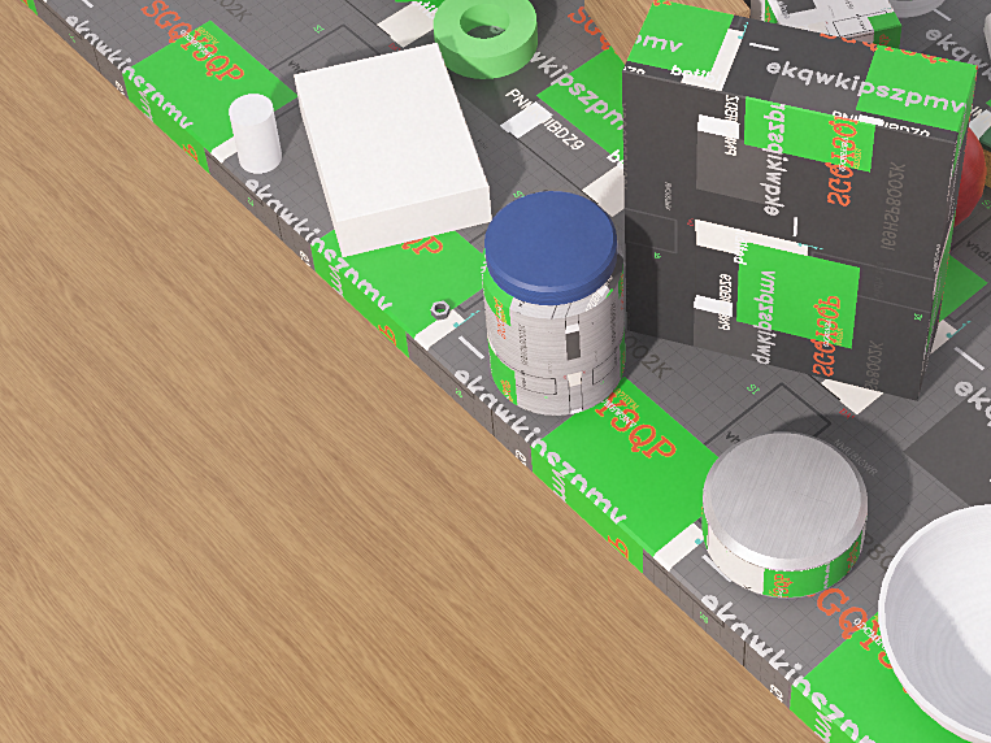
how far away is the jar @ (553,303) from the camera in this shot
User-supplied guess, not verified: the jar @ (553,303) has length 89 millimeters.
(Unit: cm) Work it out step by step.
Real span ≈ 12.5 cm
Opposite edges: (549, 191), (557, 414)
Apparent span = √((557 − 549)² + (414 − 191)²) = 223 px
Focal length ≈ 2160 px
Distance from the camera = focal length × real span ÷ apparent span = 2160 × 12.5 ÷ 223 = 121.1 cm
